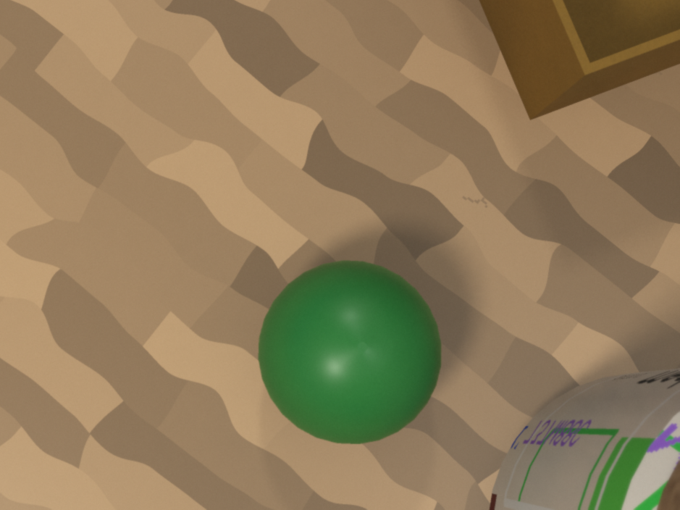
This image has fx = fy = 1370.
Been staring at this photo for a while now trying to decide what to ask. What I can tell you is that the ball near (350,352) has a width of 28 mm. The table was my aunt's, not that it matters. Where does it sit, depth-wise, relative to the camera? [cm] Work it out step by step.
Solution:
Physical size = 2.8 cm (from the question)
Edge pixels: (268, 309), (431, 394)
Apparent size = sqrt((431 - 268)^2 + (394 - 309)^2) = 184 px
Distance from the camera = focal length * physical size / apparent size = 1370 * 2.8 / 184 = 20.8 cm
